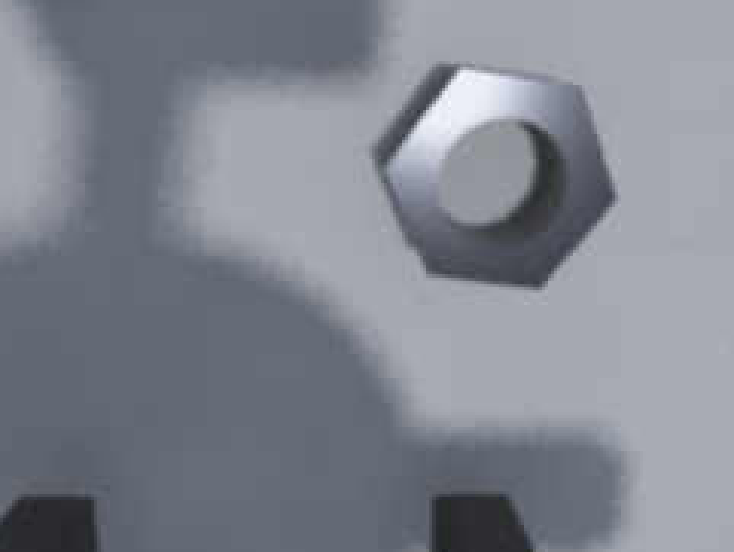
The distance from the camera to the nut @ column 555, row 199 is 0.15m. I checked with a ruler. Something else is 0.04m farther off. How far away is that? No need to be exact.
0.19m
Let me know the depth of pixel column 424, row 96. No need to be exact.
approximately 0.16m
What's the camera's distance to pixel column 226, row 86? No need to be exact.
approximately 0.16m
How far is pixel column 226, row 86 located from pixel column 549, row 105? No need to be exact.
approximately 0.06m
